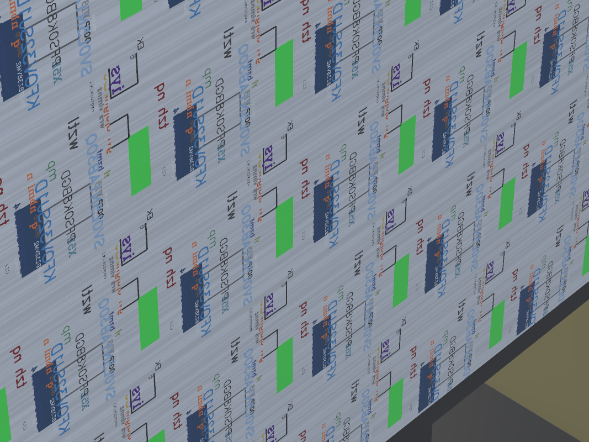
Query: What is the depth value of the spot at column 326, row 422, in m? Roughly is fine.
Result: 0.69 metres
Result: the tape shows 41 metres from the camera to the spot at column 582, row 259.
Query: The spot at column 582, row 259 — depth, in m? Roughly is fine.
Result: It looks closer to 0.79 metres, so I'd double-check that 41 metres.
